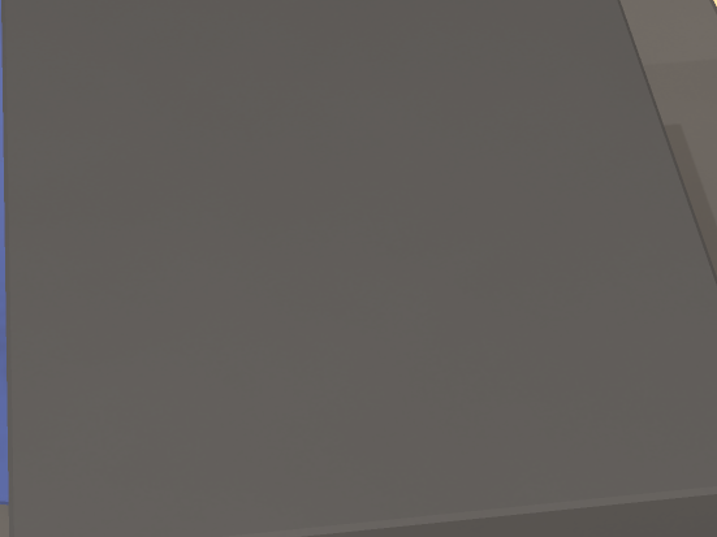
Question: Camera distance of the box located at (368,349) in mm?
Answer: 331

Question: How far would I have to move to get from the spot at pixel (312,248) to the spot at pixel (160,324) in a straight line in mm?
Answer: 29

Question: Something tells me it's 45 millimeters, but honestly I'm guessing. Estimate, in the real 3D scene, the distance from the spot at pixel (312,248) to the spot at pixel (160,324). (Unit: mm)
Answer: 29

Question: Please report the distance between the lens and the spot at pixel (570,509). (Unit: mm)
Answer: 309

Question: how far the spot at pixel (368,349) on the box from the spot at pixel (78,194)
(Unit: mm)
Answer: 60

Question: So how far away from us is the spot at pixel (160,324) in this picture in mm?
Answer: 335

